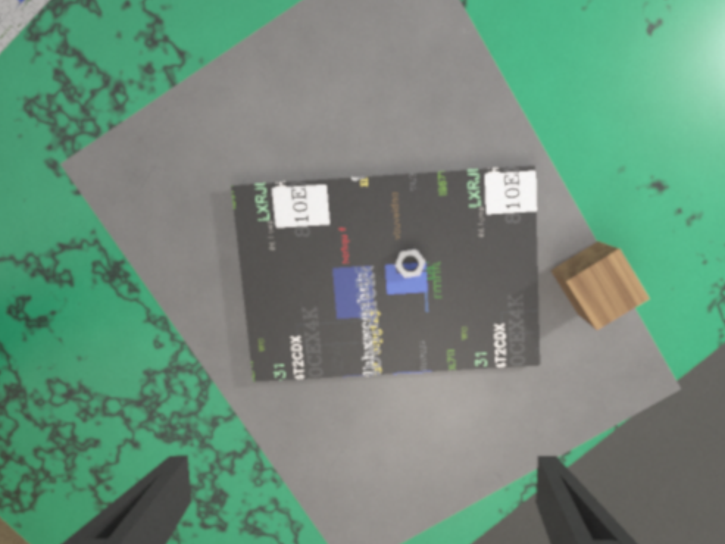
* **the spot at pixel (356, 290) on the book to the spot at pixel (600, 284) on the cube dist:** 17.5 cm
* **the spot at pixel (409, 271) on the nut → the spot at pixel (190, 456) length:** 24.2 cm
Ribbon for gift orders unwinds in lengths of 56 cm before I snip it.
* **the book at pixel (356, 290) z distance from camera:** 40.5 cm
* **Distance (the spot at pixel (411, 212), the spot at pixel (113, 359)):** 26.7 cm
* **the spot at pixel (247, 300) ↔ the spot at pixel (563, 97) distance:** 28 cm
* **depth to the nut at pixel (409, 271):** 39.2 cm
